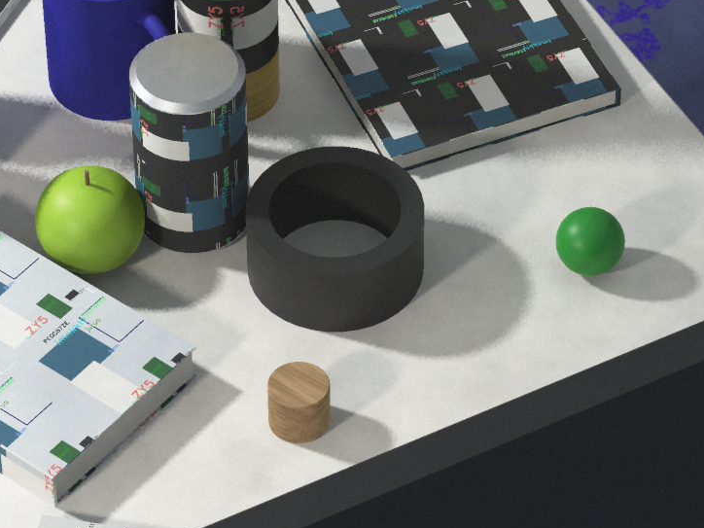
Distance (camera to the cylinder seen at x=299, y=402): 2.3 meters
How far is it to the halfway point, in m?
1.15
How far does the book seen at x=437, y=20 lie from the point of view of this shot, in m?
2.54
